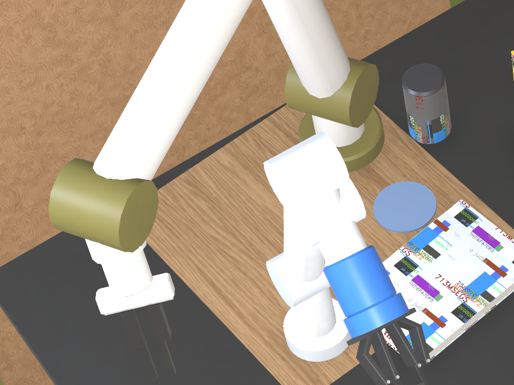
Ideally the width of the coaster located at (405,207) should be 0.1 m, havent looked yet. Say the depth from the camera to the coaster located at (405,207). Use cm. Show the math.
Physical size ≈ 9.6 cm
Opposite edges: (373, 207), (436, 207)
Apparent size = 436 - 373 = 63 px
Focal length ≈ 2100 px
Distance from the camera = focal length · physical size / apparent size = 2100 · 9.6 / 63 = 320.0 cm
